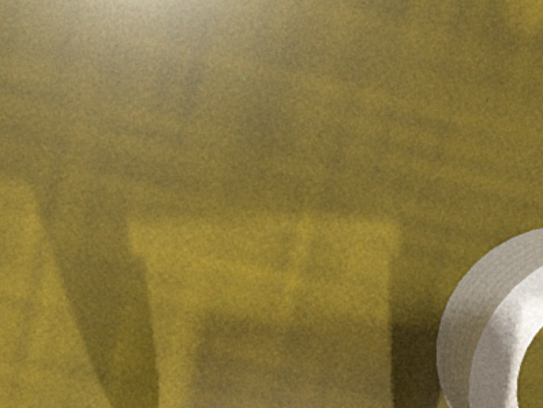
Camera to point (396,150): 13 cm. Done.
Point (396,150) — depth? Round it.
13 cm

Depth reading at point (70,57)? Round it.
roughly 12 cm

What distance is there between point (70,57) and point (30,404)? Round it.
roughly 6 cm

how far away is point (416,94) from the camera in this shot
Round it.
roughly 13 cm

